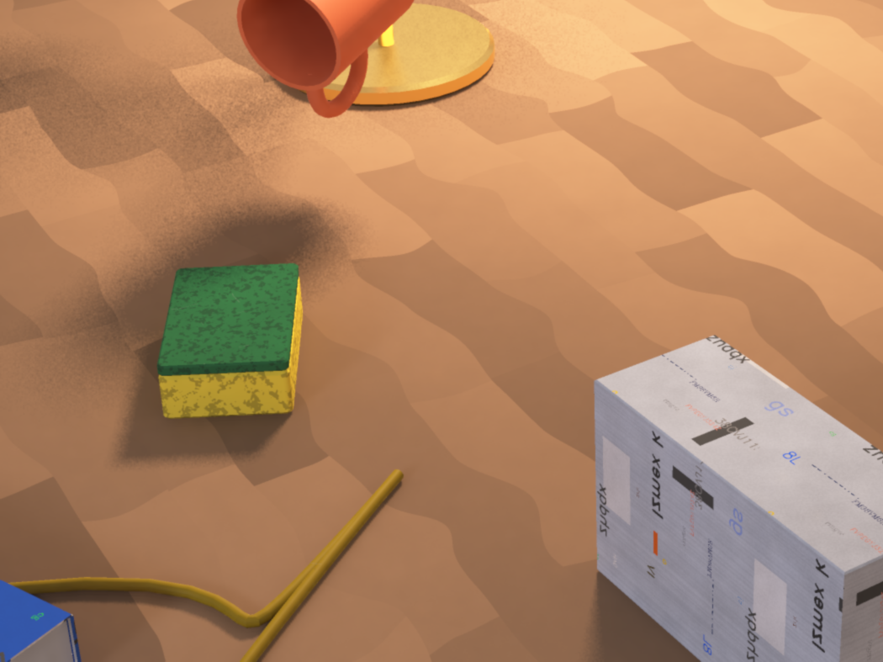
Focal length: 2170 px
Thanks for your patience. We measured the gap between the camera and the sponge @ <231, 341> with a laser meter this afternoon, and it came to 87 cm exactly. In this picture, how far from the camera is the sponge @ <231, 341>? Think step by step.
Depth ≈ 87.0 cm (given)
There's nothing to calculate: the depth is 87.0 cm.
